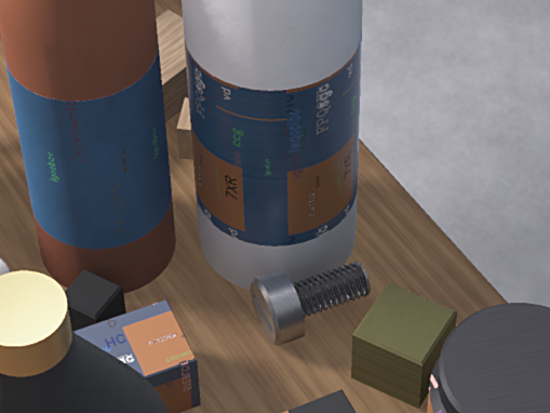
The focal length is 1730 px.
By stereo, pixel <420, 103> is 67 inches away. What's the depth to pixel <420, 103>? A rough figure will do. 67 inches
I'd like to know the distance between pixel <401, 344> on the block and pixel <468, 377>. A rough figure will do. 3 inches
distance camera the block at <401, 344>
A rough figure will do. 27 inches
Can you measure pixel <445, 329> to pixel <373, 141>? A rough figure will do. 39 inches
